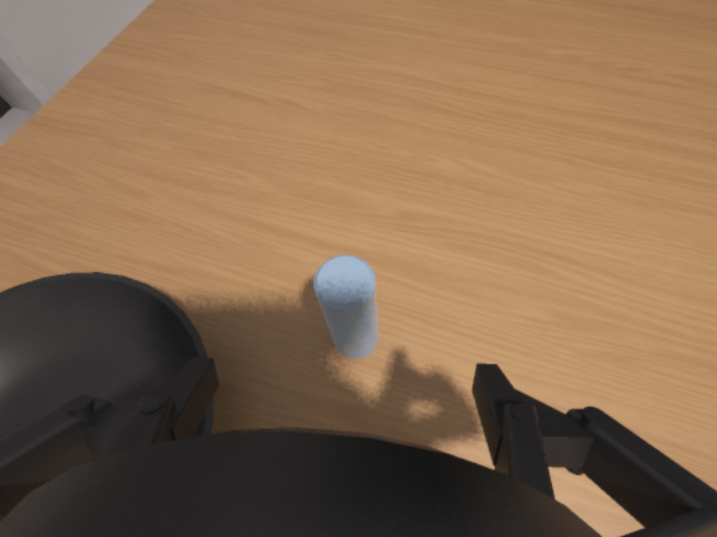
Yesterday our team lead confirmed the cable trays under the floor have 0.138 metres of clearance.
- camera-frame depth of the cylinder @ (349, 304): 0.13 metres
